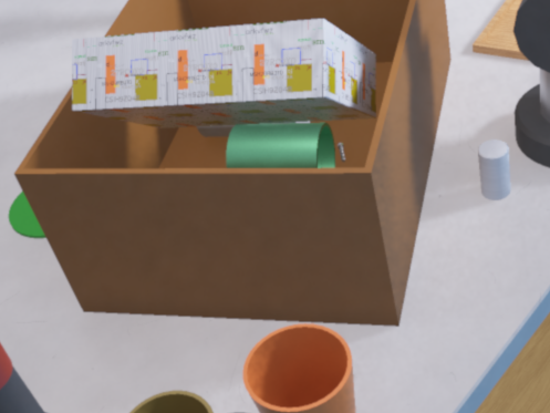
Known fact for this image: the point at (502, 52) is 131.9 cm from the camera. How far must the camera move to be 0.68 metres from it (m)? 0.639 metres.
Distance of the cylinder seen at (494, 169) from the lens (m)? ~1.081 metres.
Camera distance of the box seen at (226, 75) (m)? ~0.937 metres.
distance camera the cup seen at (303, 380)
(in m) ~0.885 metres.
